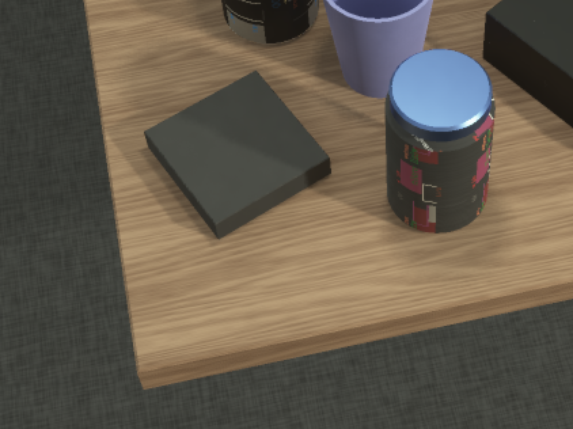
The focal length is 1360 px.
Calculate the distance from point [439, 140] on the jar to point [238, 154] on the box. Somewhere around 17.6 centimeters.
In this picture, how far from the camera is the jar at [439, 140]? About 86 centimeters.
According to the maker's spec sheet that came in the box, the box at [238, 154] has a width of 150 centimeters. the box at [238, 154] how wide It looks closer to 9.7 centimeters, so I'd double-check that 150 centimeters.
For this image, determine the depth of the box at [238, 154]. 96.4 centimeters, roughly.
